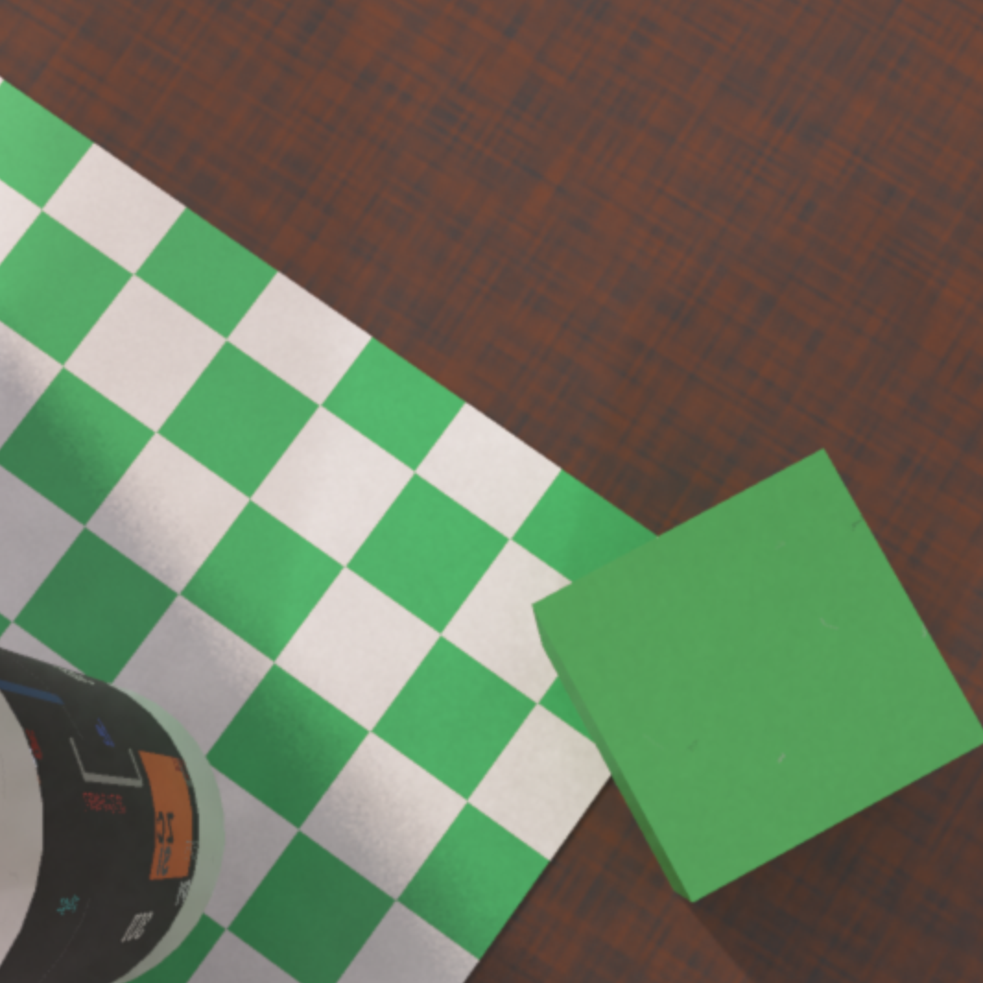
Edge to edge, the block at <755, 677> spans 1.7 inches.
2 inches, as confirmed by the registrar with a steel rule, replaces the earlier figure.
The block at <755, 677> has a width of 2 inches.
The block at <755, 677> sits 8.8 inches from the camera.
